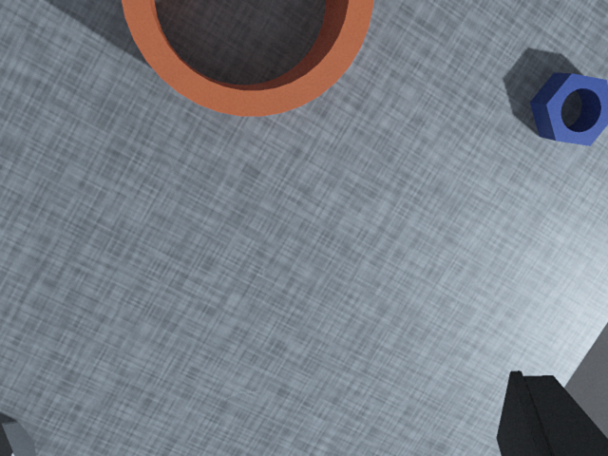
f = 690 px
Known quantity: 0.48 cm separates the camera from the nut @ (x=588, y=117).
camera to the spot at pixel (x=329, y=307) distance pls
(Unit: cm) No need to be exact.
35 cm
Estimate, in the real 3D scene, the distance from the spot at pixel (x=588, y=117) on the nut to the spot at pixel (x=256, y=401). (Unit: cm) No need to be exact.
22 cm
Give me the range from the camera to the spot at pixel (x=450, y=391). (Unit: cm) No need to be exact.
37 cm
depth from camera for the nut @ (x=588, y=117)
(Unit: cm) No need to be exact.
That 0.48 cm doesn't fit this picture. I'd estimate 34 cm.
